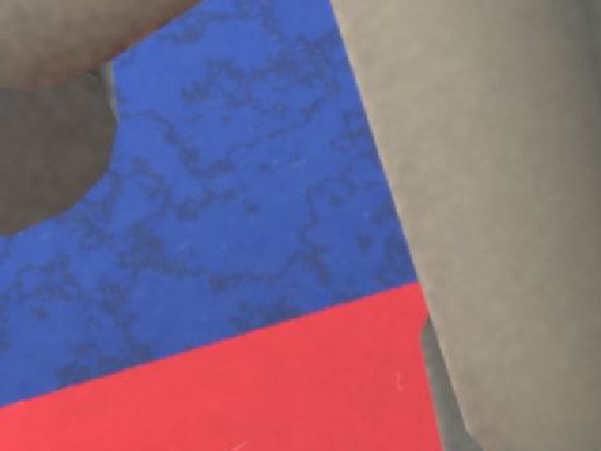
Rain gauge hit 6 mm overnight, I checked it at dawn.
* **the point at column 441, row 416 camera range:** 698 mm
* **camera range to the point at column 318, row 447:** 828 mm
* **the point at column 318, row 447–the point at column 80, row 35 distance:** 299 mm
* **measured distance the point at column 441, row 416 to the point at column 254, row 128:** 1432 mm
